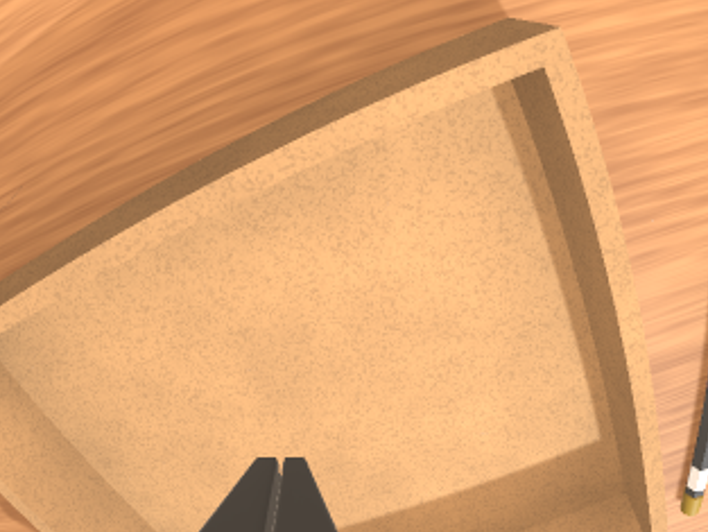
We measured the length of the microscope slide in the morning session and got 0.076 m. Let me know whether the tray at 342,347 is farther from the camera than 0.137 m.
yes

